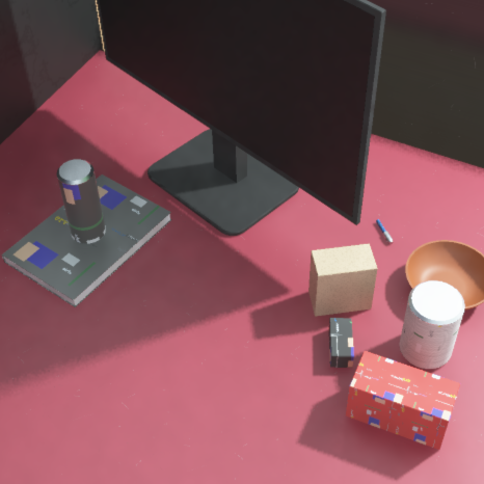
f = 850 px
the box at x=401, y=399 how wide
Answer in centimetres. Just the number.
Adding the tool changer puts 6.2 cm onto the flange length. 12.6
